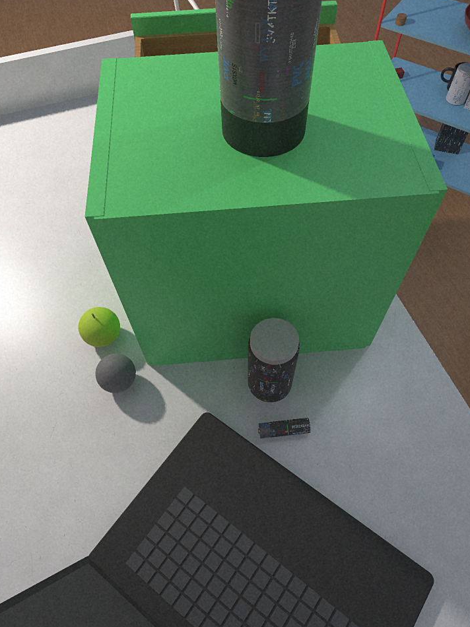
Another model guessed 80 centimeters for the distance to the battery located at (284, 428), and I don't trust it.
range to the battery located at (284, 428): 64 centimeters
